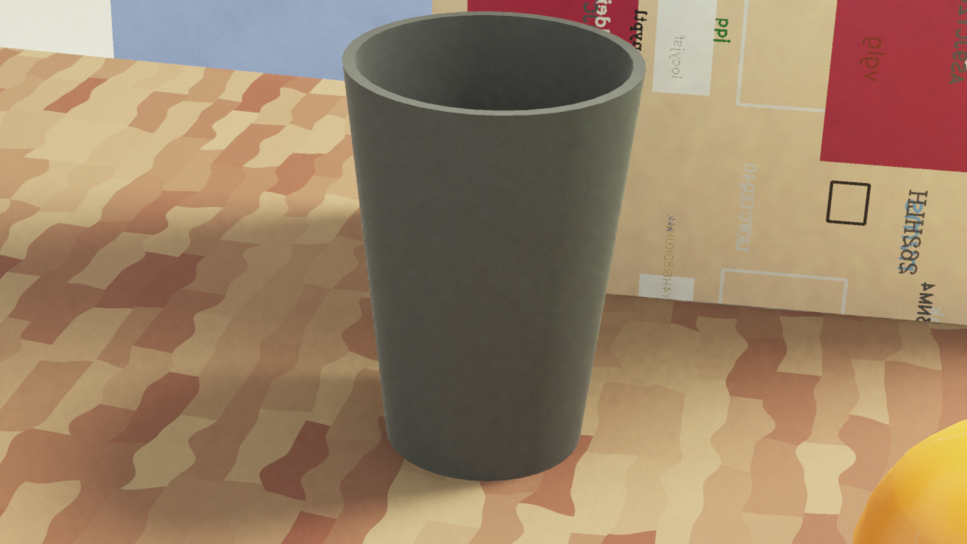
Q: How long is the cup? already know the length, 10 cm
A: From what you told me, 10 cm.
